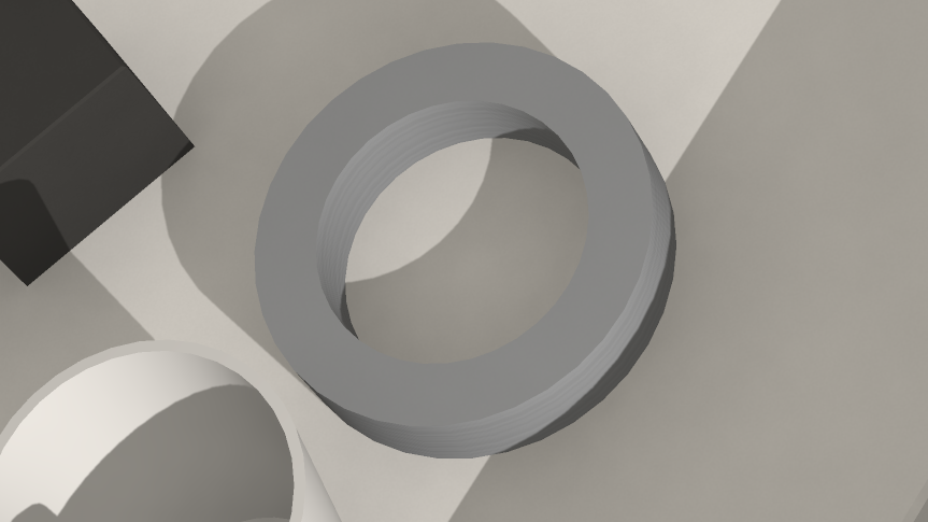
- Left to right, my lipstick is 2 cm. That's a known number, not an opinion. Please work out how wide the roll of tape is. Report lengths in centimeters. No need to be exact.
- 11 cm
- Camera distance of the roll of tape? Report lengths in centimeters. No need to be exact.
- 113 cm
